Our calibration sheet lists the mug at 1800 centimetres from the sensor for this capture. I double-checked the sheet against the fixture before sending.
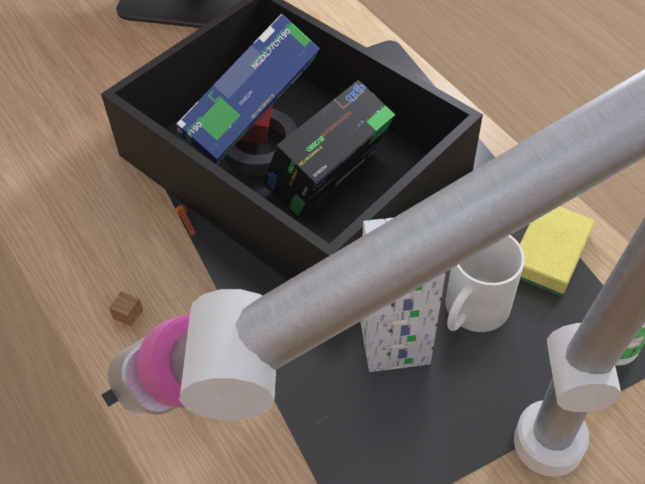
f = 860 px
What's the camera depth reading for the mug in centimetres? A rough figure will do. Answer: 1800 centimetres can't be right. It looks like about 99 centimetres.
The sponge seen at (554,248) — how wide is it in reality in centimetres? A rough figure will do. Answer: Approximately 7 centimetres
